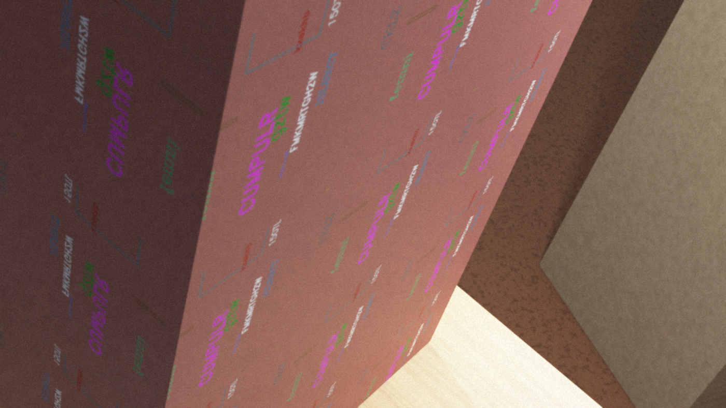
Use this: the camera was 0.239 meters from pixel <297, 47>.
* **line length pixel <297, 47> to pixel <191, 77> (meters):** 0.025
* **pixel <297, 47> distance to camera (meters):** 0.239
